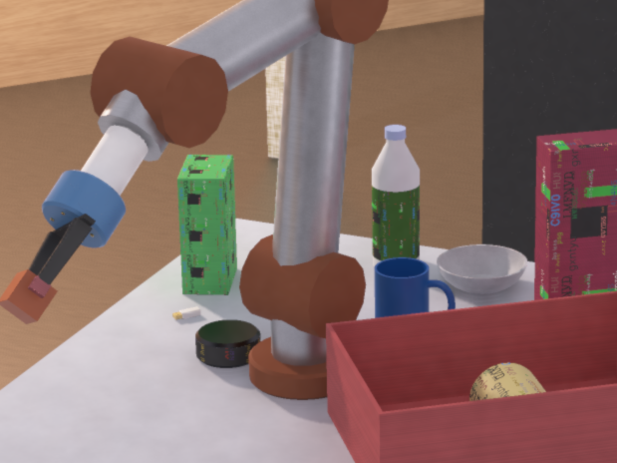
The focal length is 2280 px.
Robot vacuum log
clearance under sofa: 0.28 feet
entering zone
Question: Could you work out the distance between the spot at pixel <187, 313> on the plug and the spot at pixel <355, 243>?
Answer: That's roughly 1.2 feet.

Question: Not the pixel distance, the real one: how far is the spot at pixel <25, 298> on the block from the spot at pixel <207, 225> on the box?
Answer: approx 2.2 feet

